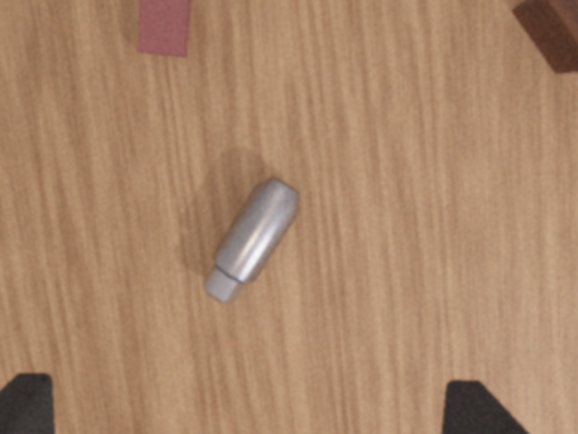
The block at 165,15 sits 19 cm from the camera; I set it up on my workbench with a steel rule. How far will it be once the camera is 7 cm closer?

12 cm

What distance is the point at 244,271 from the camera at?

19.8 cm

